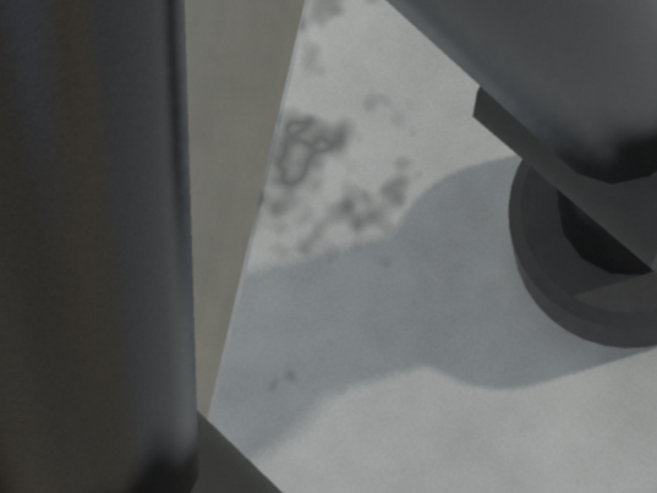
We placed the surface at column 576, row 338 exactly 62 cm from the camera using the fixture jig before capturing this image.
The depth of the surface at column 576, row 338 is 62 cm.
